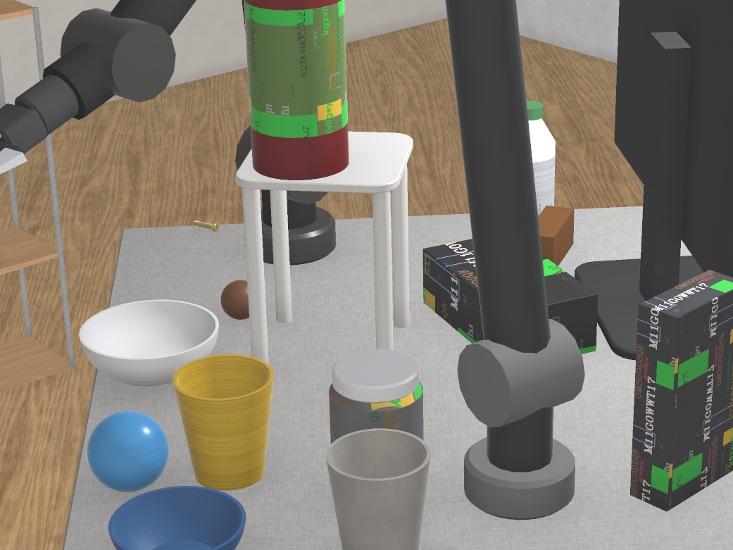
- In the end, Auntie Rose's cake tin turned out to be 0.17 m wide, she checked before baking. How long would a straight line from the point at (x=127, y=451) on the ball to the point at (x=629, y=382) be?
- It's about 0.48 m.
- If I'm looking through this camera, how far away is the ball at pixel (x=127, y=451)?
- Estimated at 1.39 m.
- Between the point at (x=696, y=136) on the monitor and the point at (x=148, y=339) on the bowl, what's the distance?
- About 0.56 m, straight-line.
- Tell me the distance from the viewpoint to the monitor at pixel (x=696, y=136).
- 1.6 m.
